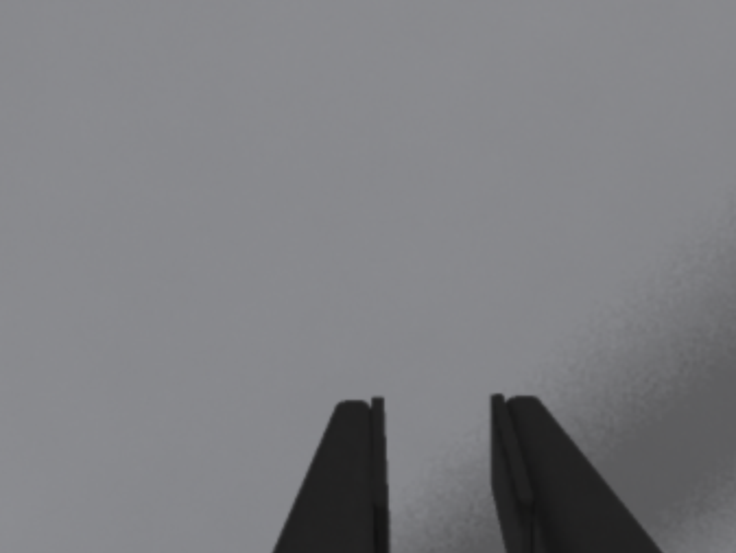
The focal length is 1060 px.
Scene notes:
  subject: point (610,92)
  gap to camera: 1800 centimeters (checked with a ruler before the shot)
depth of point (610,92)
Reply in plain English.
It looks closer to 36.4 centimeters, so I'd double-check that 1800 centimeters.
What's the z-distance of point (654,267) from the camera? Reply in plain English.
Point (654,267) sits about 38.2 centimeters away.
